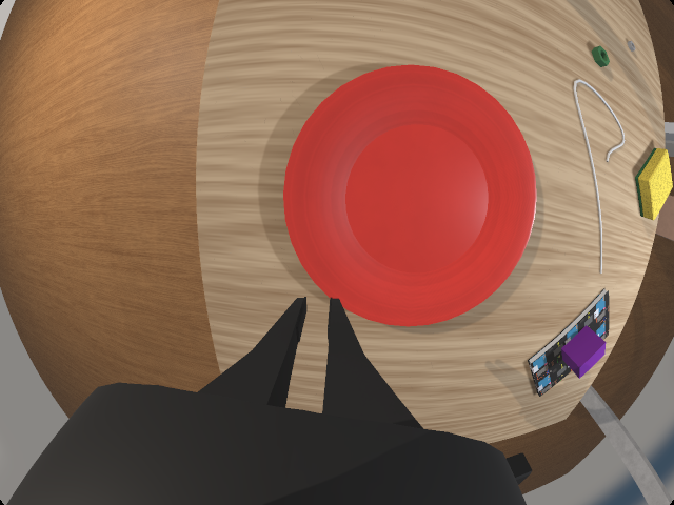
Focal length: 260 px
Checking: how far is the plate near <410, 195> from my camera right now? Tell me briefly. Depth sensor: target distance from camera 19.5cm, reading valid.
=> It's 19.5cm.
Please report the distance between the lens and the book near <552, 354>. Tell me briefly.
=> The camera is 24.3cm from the book near <552, 354>.
